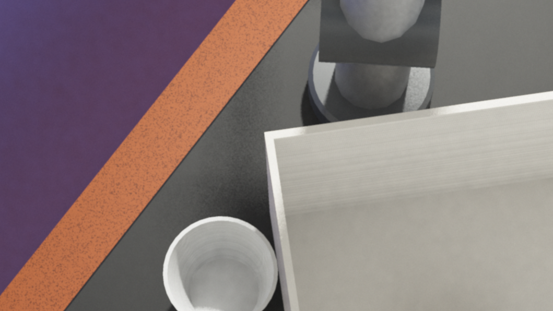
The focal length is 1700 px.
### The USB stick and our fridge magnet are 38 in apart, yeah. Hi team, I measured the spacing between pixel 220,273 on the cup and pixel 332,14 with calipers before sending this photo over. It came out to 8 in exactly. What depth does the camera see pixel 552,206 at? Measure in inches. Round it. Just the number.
42

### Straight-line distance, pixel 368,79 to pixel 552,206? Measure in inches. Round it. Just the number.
6

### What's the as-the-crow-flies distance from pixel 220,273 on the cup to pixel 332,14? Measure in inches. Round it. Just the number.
8

